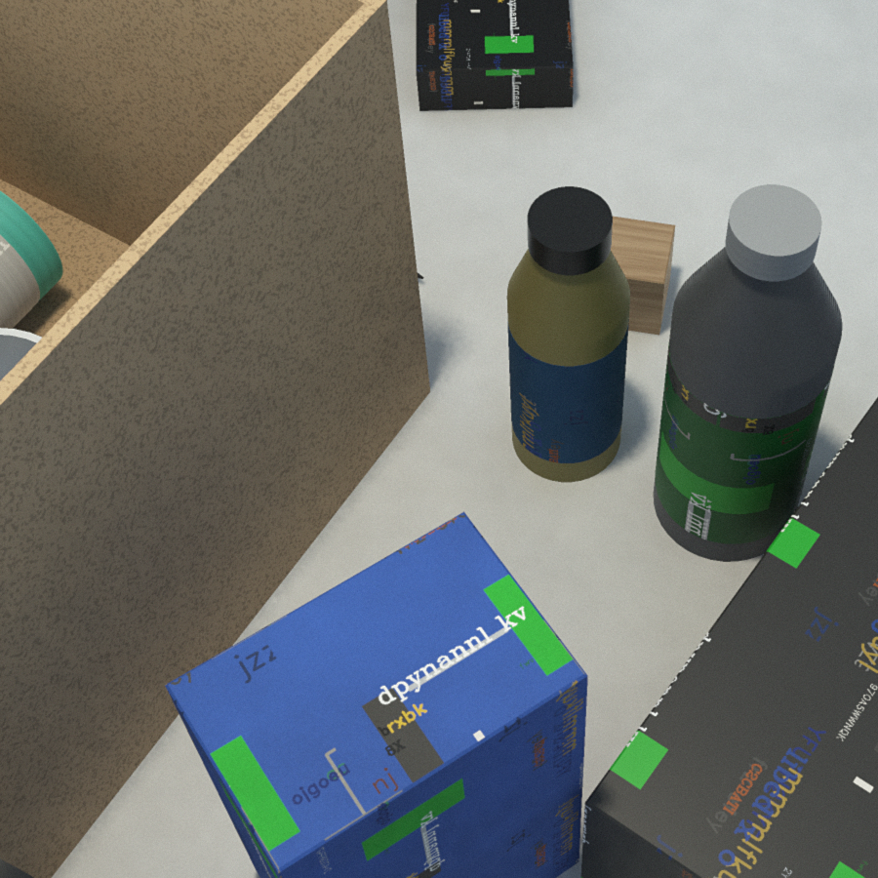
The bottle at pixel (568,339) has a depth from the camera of 58.6 centimeters.
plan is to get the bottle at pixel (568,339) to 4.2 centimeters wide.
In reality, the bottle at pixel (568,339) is 4.5 centimeters wide.
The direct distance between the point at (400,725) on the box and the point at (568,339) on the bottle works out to 19.4 centimeters.
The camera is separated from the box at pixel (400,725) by 43.6 centimeters.
